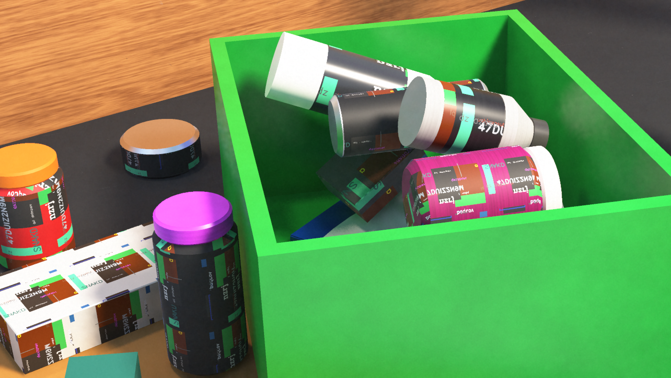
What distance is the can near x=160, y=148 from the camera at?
1120 millimeters
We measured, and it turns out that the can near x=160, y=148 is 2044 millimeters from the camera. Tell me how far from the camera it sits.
2044 millimeters
